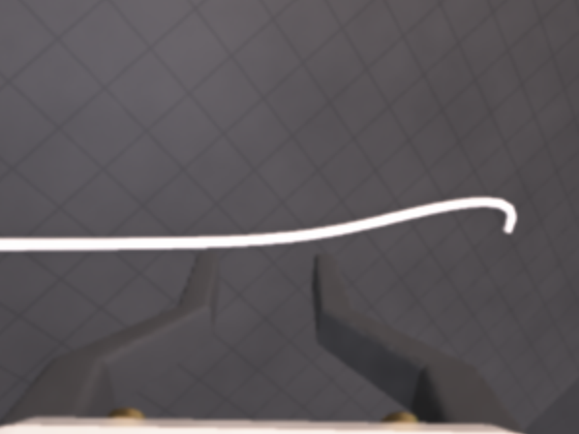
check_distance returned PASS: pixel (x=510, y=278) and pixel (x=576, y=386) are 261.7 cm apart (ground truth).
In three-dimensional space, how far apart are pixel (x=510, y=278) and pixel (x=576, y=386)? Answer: 261.7 cm
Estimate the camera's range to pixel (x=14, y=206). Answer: 21.6 cm
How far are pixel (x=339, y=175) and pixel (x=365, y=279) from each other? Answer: 7.5 cm
